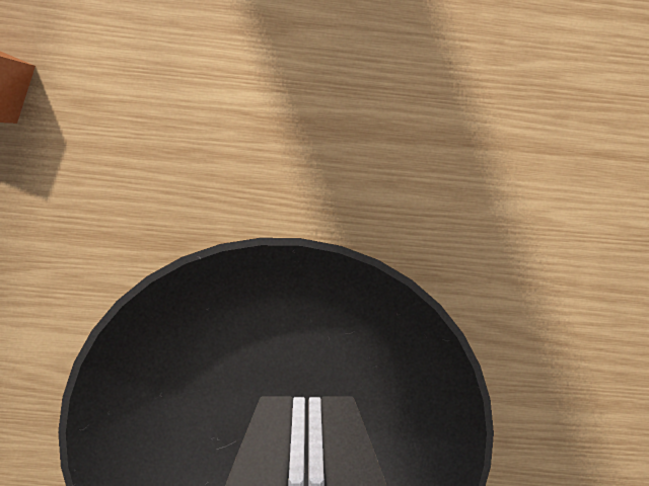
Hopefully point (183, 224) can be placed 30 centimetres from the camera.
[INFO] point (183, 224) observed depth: 25 centimetres
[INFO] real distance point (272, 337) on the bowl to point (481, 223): 11 centimetres
